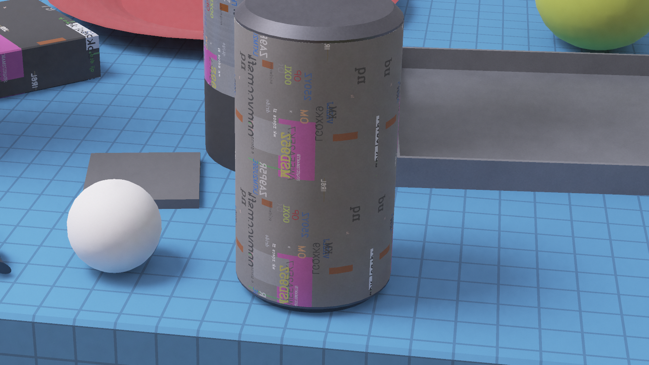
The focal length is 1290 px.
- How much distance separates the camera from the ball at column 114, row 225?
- 0.53 metres.
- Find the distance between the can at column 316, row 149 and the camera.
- 0.492 metres.
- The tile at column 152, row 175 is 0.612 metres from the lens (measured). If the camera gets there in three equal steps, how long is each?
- 0.204 metres.
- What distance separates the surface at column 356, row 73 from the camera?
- 0.467 metres.
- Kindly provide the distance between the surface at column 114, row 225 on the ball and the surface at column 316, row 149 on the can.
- 0.093 metres.
